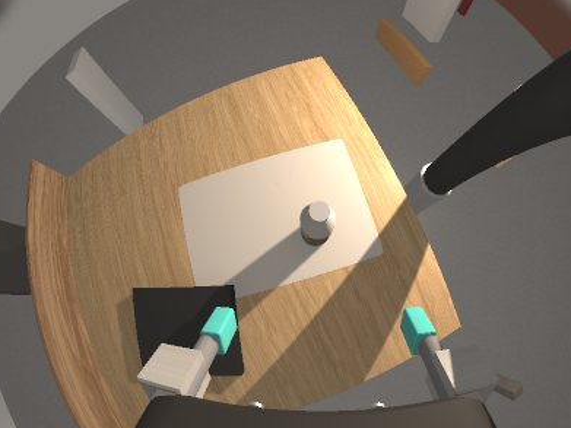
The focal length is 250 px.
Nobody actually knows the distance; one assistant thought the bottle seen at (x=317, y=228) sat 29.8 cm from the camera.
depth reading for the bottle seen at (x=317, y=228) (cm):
37.7
